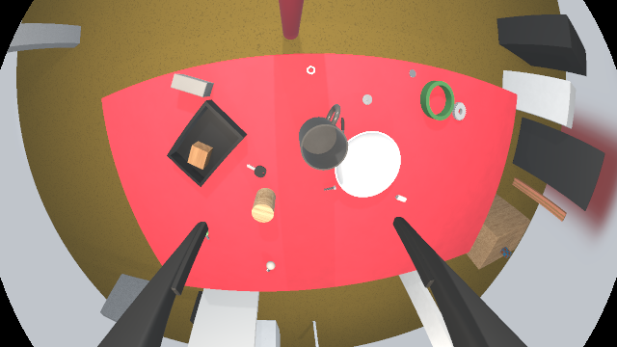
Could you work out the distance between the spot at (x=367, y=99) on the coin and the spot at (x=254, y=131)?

~24.8cm

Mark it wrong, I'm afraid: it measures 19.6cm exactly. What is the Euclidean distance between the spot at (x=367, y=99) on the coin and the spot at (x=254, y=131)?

19.6cm

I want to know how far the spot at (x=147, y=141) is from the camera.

~30.5cm

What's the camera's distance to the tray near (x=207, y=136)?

~31.5cm

